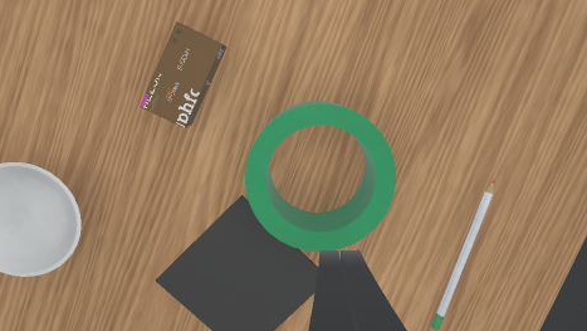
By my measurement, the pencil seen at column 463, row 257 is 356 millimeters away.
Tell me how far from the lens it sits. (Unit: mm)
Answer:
The depth is 356 millimeters.
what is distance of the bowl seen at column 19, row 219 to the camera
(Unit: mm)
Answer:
Depth: 355 millimeters.
